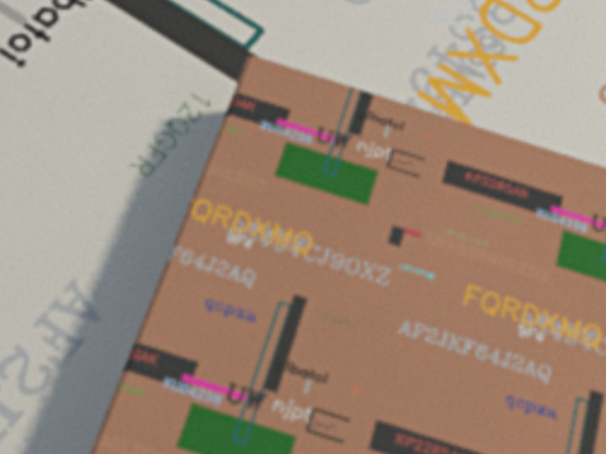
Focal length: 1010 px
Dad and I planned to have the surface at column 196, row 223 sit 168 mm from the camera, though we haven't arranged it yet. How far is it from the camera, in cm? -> In camera coordinates, the surface at column 196, row 223 has a depth of 20.2 centimetres.
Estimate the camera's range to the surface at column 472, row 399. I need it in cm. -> Along the camera's viewing axis, the surface at column 472, row 399 is 19.1 centimetres out.
